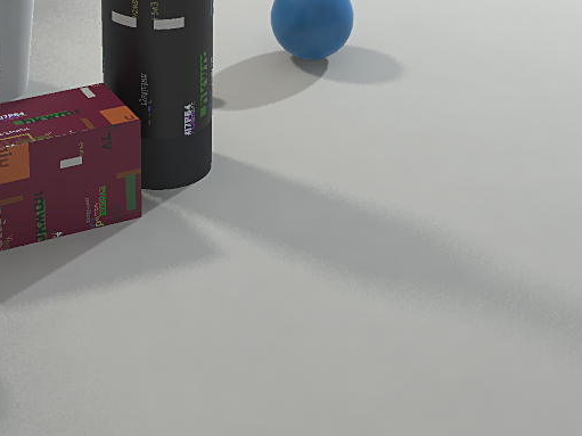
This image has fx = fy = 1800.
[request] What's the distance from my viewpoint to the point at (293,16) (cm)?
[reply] approx. 139.9 cm
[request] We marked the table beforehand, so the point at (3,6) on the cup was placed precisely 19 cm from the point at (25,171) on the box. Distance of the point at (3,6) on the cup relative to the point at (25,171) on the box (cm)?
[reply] 19 cm
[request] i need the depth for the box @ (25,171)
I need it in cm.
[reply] approx. 106 cm
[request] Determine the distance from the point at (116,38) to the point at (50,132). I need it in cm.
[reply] approx. 8.1 cm
